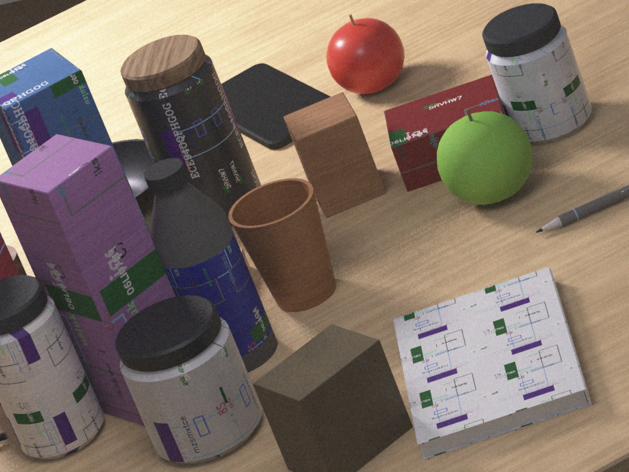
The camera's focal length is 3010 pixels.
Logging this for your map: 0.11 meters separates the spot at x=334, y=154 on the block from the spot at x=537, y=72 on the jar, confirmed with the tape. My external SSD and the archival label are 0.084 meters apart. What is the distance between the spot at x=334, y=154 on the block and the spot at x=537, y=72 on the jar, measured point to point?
0.11 meters
